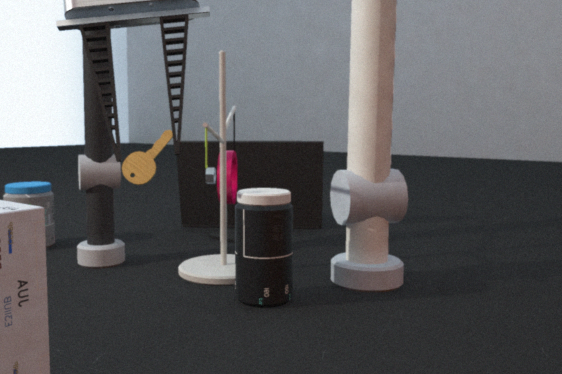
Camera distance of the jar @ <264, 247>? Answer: Maybe 710mm.
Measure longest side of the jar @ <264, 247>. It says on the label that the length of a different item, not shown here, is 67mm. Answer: My estimate is 151mm.
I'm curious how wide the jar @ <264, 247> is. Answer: roughly 73mm
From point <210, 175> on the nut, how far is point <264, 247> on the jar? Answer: It's about 112mm.
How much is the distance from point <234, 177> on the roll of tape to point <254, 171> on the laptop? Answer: I'd say 150mm.
